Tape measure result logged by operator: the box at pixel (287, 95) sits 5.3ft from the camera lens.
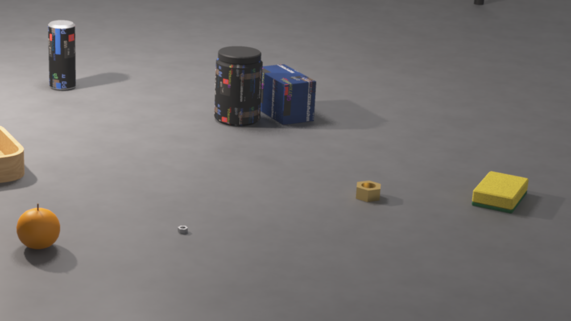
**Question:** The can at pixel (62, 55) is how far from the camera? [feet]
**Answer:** 5.6

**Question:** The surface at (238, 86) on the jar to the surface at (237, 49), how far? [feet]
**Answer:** 0.2

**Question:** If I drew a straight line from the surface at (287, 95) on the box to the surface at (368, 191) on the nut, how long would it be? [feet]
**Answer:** 0.9

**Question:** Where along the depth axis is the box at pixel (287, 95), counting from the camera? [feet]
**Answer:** 5.3

